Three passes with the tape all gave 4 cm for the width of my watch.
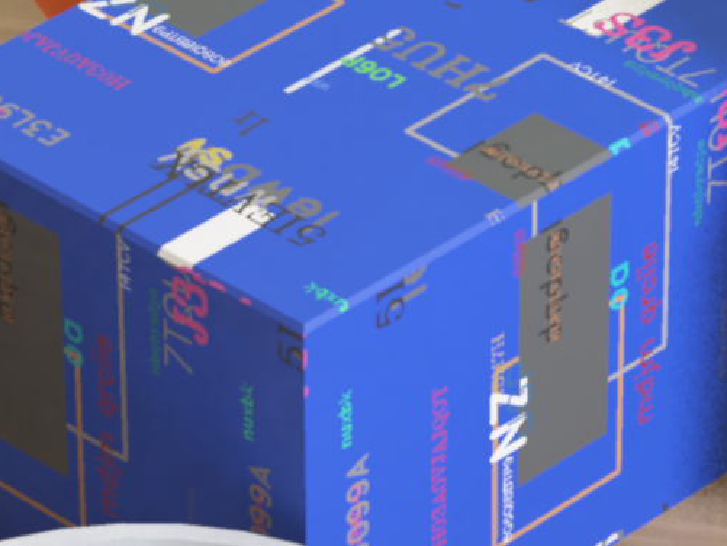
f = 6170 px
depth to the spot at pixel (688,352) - 80 cm.
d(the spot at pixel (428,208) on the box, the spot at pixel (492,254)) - 1 cm.
